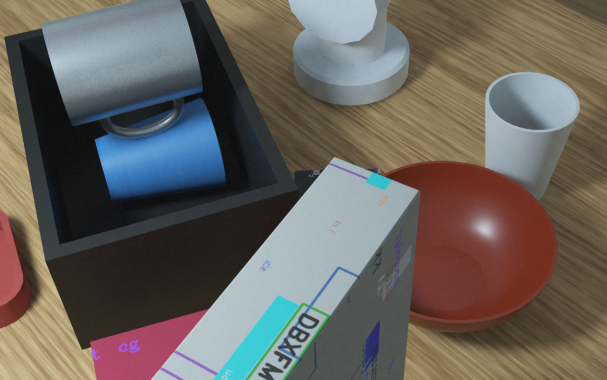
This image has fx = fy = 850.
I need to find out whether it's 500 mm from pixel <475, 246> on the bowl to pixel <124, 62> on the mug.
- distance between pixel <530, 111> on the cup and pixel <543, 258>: 160 mm
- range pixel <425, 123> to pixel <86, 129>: 362 mm
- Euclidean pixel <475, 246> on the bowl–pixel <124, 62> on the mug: 349 mm
